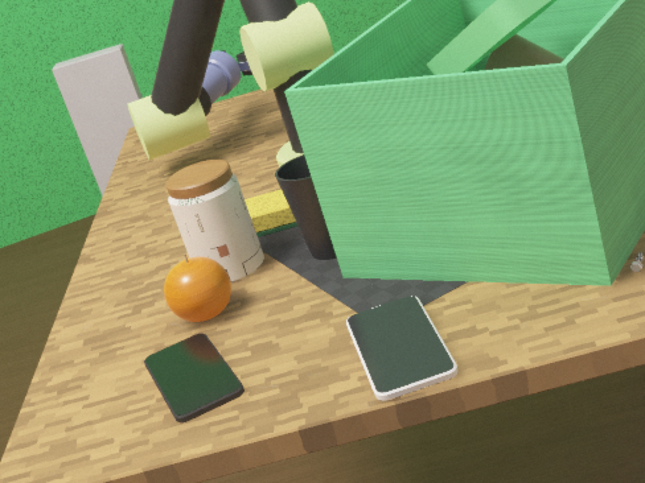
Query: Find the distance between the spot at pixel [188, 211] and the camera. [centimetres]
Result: 121 cm
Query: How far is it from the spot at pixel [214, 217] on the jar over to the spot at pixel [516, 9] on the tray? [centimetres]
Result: 40 cm
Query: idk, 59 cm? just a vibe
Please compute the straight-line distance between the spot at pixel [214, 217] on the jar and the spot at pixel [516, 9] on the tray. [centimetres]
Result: 40 cm
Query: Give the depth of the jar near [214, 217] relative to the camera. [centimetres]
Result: 121 cm
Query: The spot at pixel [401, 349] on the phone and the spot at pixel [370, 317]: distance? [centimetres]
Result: 8 cm
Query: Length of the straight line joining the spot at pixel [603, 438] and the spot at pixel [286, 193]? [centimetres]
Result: 108 cm
